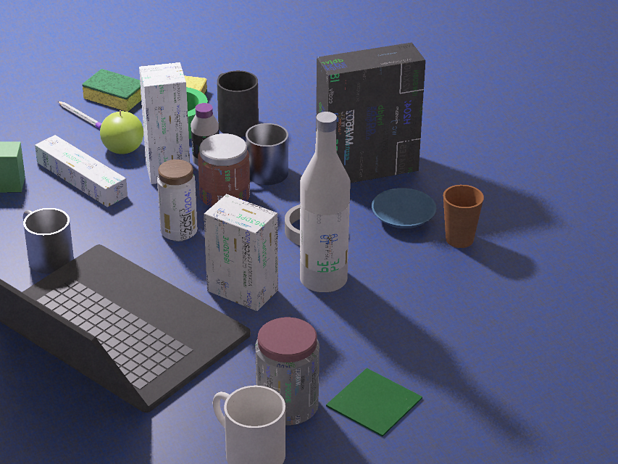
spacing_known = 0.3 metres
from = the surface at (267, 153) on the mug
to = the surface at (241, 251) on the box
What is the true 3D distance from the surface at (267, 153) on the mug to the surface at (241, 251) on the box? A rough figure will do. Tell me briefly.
0.3 metres
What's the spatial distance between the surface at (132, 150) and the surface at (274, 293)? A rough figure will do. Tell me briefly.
0.4 metres
